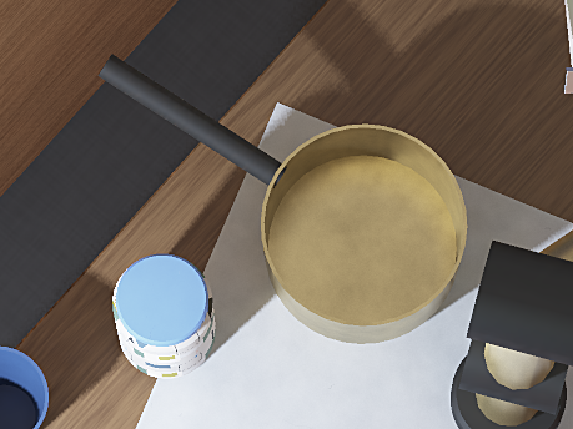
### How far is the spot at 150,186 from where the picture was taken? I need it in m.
Maybe 4.52 m.

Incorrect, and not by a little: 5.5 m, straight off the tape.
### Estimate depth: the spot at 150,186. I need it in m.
The stated value is 5.5 m.

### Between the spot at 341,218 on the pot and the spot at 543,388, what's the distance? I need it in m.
It comes to 0.4 m.

